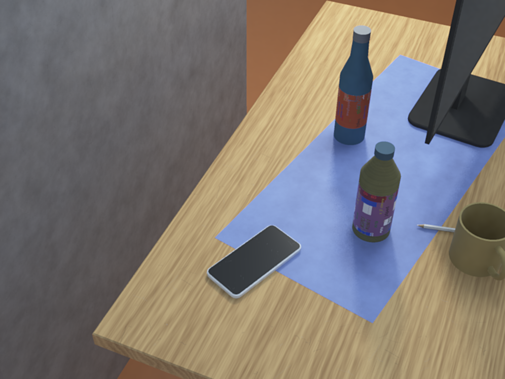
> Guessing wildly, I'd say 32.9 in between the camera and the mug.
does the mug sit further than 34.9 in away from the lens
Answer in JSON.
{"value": true}
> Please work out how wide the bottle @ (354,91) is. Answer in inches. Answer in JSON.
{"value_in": 2.3}
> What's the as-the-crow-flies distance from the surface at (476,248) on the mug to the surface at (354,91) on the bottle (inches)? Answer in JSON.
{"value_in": 14.2}
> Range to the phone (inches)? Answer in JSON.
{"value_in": 44.5}
